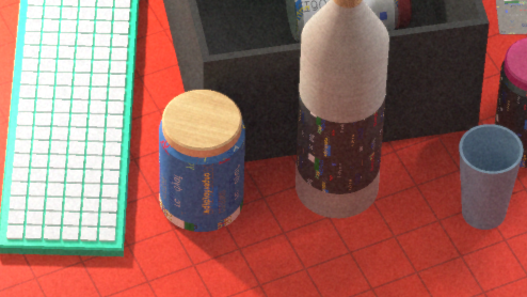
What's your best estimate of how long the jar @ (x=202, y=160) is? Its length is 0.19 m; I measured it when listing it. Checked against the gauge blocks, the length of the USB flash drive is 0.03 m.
0.19 m
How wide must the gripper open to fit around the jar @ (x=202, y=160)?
0.11 m
